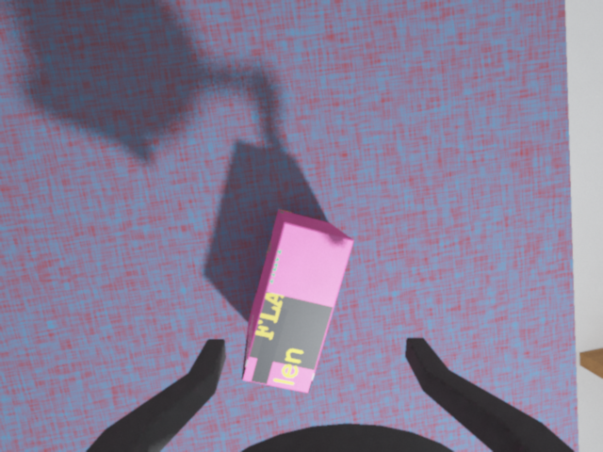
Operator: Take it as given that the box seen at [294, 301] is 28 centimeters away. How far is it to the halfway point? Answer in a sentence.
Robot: It works out to 14 centimeters.
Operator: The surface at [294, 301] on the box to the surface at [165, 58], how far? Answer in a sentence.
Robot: It comes to 26.7 centimeters.
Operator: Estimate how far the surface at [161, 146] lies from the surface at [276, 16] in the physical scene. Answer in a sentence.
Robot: I get 17.3 centimeters.
